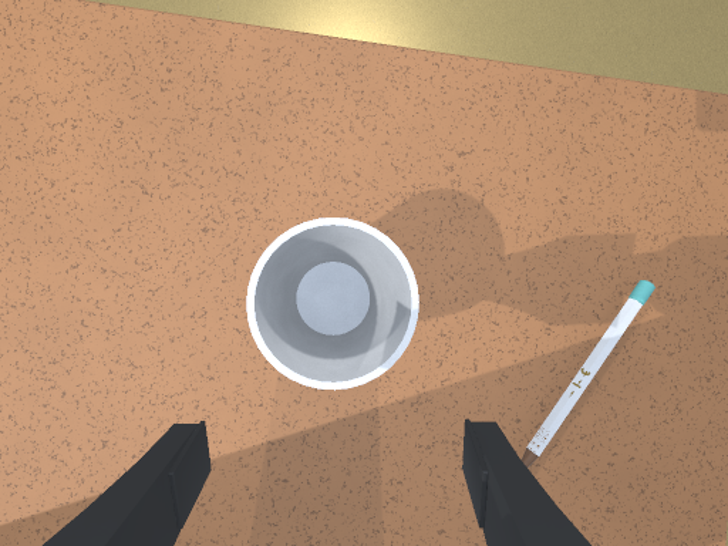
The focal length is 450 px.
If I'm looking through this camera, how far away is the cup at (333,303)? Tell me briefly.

I'd say 25.5 cm.

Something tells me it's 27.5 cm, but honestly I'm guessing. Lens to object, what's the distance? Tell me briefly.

That's 25.5 cm.

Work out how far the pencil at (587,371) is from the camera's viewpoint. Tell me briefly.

Estimated at 25.9 cm.

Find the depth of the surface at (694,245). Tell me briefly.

Approximately 27.6 cm.

